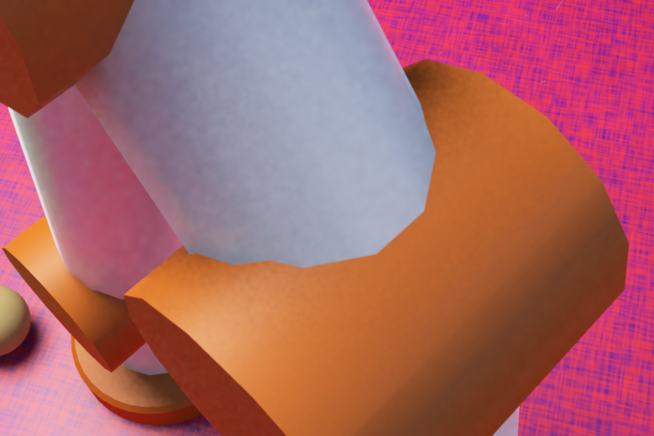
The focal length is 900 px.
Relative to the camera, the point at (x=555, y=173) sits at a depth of 25 cm.
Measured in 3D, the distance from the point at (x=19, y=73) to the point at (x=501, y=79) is 70 cm.
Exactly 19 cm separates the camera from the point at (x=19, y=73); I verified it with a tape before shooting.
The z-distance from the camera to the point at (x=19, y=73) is 19 cm.
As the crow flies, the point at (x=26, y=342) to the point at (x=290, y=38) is 55 cm.
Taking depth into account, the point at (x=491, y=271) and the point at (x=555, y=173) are 3 cm apart.
